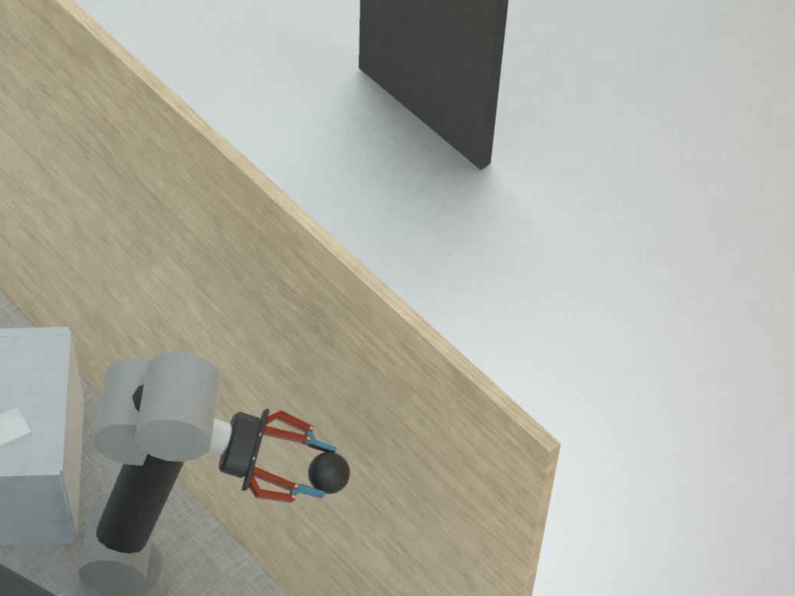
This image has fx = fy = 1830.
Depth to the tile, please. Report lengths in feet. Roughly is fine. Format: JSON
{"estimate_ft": 9}
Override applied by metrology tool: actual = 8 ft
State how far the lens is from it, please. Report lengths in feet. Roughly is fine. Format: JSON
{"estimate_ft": 8}
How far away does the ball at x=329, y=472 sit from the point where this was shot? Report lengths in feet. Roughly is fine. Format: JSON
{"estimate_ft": 7}
